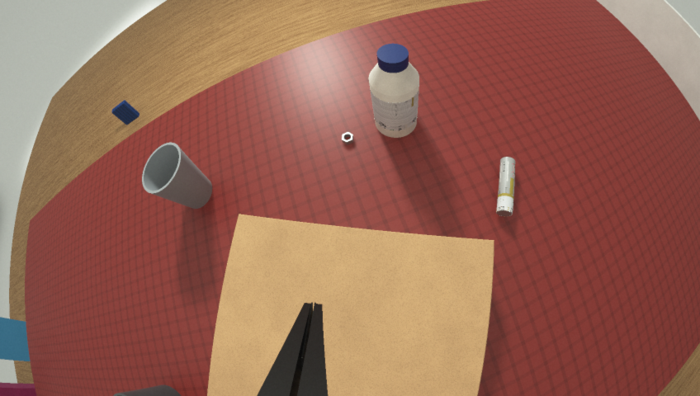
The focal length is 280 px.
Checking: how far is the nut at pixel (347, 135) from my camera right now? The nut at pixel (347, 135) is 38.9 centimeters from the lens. It's 38.9 centimeters, as stated.
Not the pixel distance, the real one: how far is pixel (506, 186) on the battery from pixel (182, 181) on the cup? I get 40.6 centimeters.
